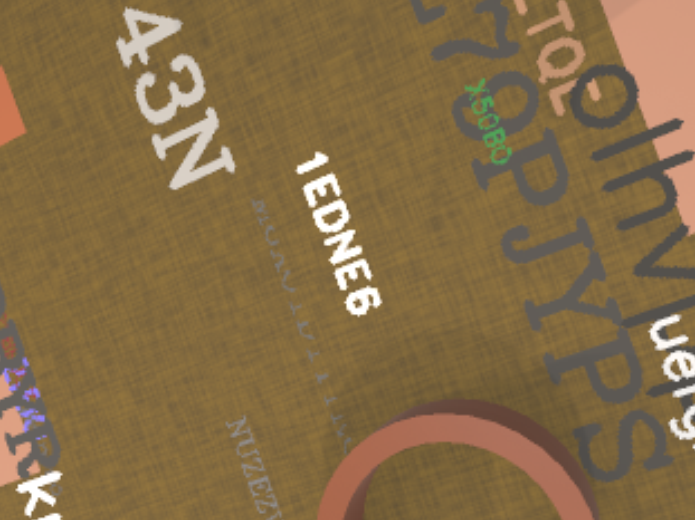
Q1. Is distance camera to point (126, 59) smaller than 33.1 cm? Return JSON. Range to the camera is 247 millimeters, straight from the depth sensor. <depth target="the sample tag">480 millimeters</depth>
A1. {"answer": true}

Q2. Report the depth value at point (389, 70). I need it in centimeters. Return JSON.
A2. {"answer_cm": 21.5}

